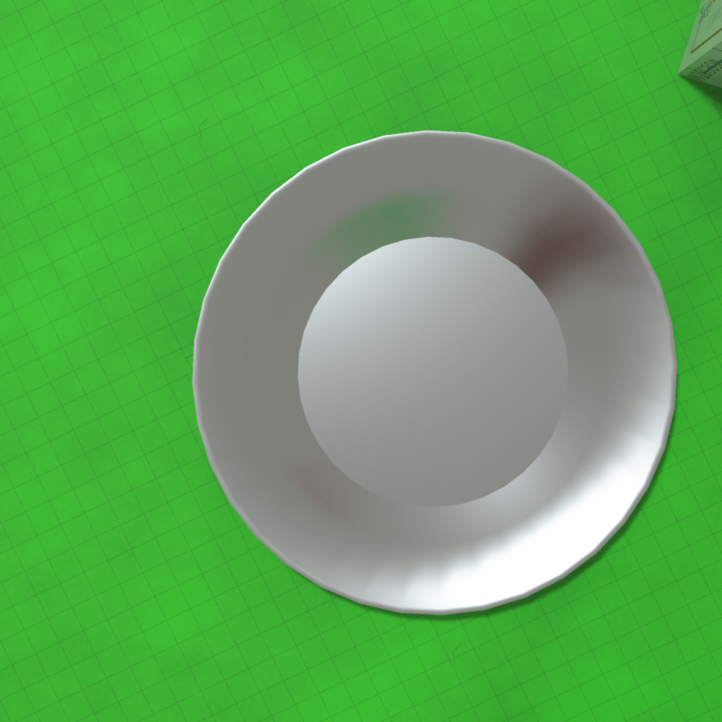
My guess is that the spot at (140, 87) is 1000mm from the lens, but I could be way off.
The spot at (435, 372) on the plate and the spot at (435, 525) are 68mm apart.
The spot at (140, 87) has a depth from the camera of 745mm.
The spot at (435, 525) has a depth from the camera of 743mm.
